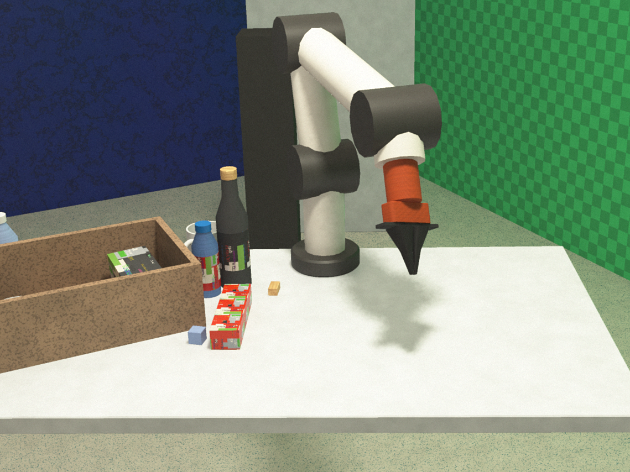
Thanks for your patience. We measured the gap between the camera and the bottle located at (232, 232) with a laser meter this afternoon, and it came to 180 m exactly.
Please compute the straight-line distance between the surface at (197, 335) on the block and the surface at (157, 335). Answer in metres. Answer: approximately 0.08 m
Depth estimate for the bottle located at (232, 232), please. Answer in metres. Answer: 180 m can't be right. It looks like about 1.68 m.
